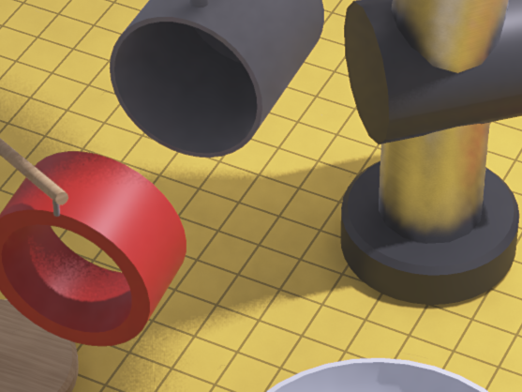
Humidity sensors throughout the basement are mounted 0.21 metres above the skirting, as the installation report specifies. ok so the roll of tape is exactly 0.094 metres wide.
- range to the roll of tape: 1.177 metres
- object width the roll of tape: 0.094 metres
